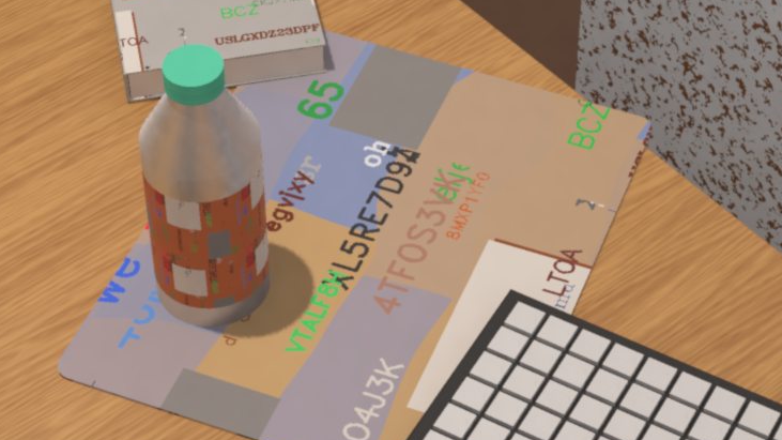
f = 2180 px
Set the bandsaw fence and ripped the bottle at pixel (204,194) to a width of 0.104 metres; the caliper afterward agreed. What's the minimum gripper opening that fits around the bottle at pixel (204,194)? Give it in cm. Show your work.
Actual size = 10.4 cm, as given
There's nothing to calculate: the width is 10.4 cm.
